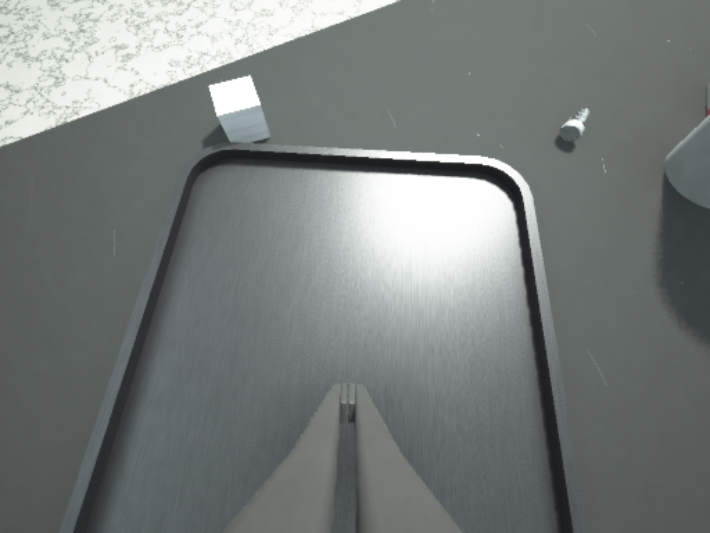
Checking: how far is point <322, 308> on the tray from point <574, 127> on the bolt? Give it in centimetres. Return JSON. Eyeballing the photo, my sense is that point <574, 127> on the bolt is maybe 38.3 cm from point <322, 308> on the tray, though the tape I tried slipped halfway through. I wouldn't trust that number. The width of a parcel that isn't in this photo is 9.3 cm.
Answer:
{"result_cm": 23.1}
